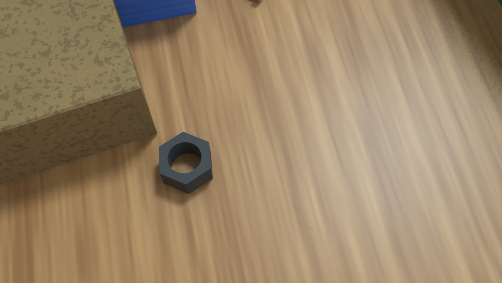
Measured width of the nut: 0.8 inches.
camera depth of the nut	9.2 inches.
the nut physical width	0.8 inches.
